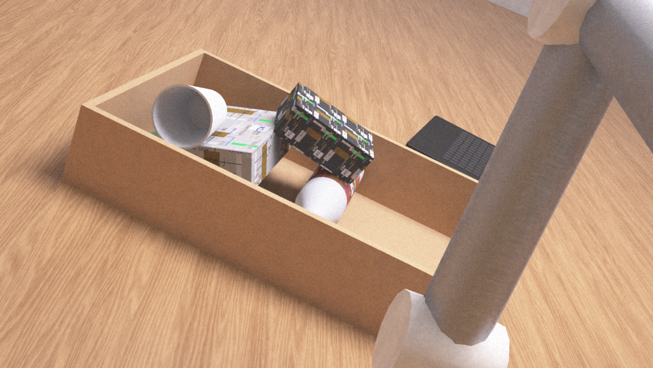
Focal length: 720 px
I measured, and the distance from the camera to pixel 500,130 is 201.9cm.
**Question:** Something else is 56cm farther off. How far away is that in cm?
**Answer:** 257.9cm.

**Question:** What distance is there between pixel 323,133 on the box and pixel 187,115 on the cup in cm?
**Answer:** 20.5cm.

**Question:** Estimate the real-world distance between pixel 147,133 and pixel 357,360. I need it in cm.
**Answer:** 39.1cm.

